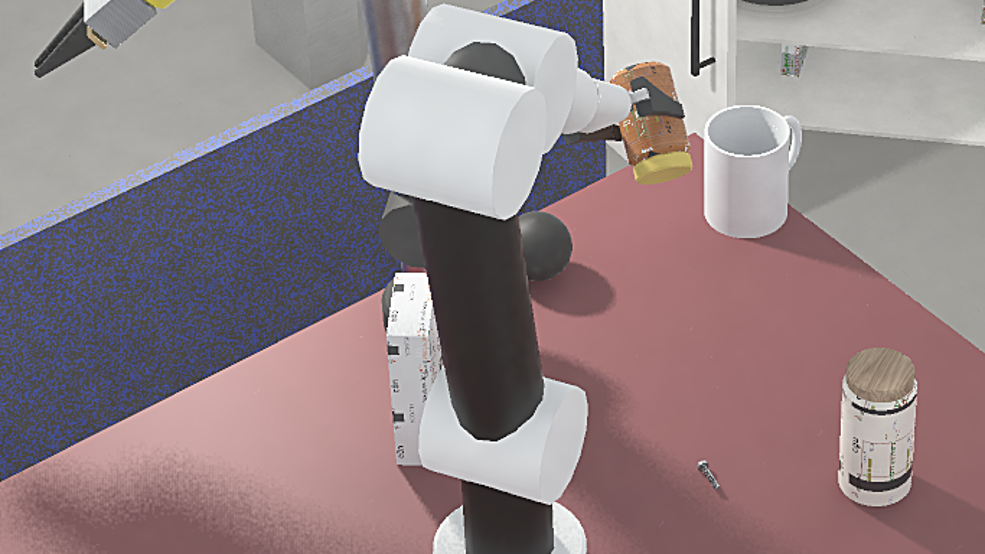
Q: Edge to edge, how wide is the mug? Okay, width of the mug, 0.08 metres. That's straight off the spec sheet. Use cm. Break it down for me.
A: Real span = 8.0 cm (from the question)
Answer: 8.0 cm
